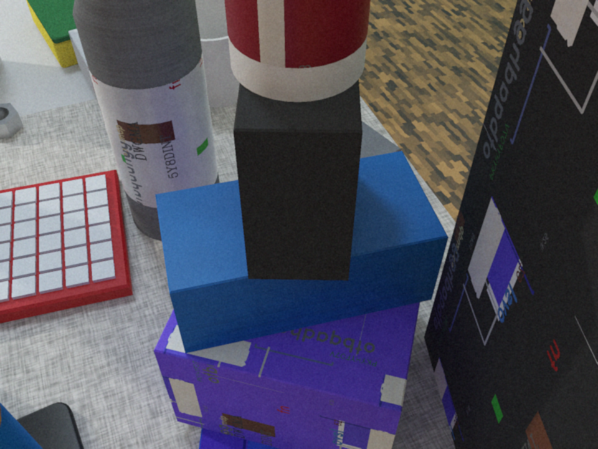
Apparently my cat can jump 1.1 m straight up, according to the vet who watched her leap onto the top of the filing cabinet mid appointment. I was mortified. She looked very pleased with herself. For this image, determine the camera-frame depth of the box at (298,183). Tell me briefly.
0.248 m from the camera.
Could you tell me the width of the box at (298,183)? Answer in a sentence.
I'd say 0.047 m.
